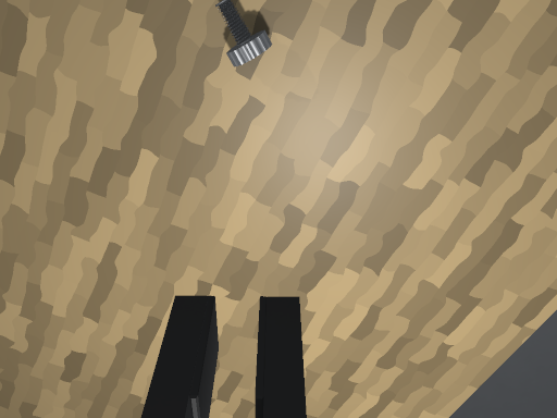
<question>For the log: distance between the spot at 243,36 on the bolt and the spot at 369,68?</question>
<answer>11.9 cm</answer>
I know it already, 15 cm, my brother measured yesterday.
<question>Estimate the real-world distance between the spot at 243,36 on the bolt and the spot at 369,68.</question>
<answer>15 cm</answer>
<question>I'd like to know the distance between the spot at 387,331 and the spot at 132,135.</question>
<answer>47.6 cm</answer>
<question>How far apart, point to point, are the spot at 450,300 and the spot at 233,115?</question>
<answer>42.1 cm</answer>
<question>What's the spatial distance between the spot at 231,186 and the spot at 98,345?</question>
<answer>36.9 cm</answer>
